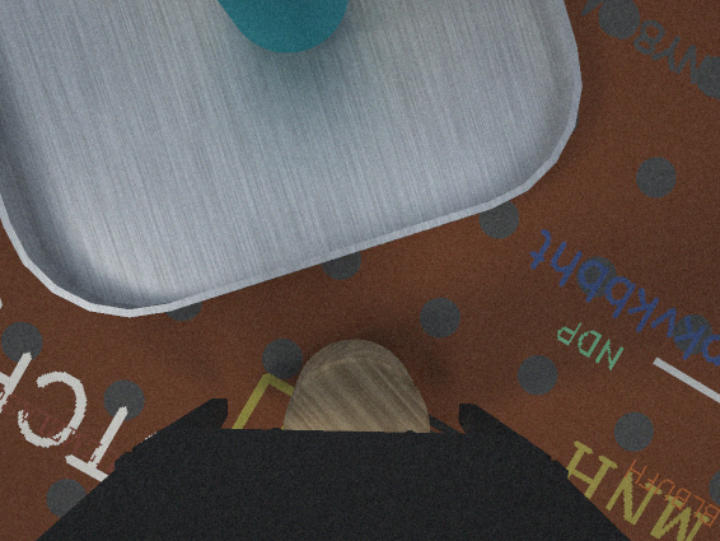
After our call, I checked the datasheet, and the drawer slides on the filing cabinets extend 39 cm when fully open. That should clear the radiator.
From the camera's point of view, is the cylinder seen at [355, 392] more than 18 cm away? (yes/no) No
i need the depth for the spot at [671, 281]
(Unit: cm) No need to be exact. 16 cm
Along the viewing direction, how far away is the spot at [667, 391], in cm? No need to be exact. 16 cm
